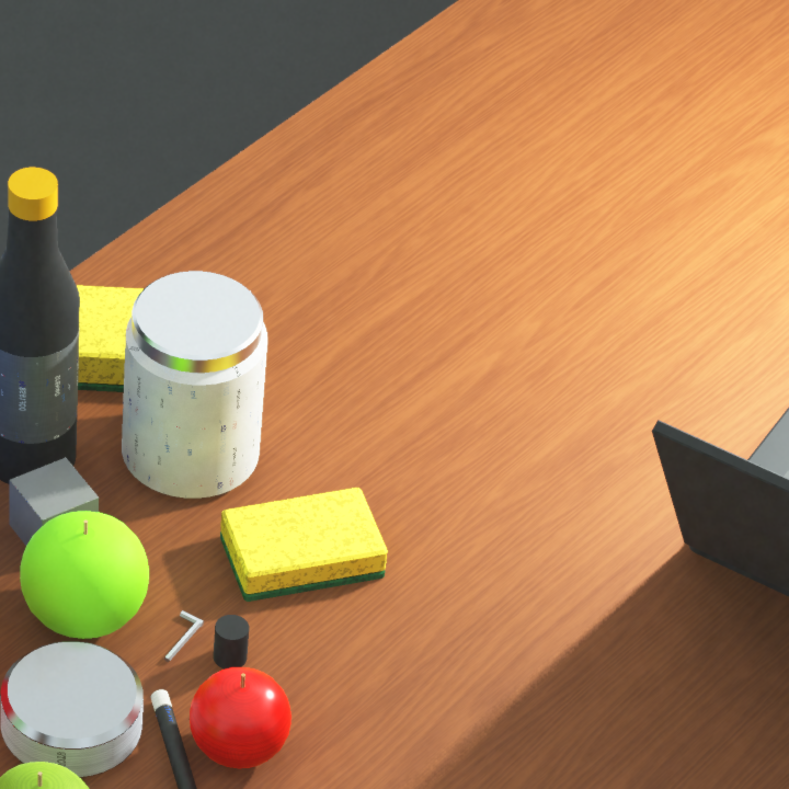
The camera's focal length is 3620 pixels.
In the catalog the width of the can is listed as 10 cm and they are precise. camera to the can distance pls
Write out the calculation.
Physical size ≈ 10.0 cm (given)
Endpoints: (1, 705), (141, 712)
Size in pixels = √((141 − 1)² + (712 − 705)²) = 140 px
Distance = focal length × physical size / size in pixels = 3620 × 10.0 / 140 = 258.6 cm
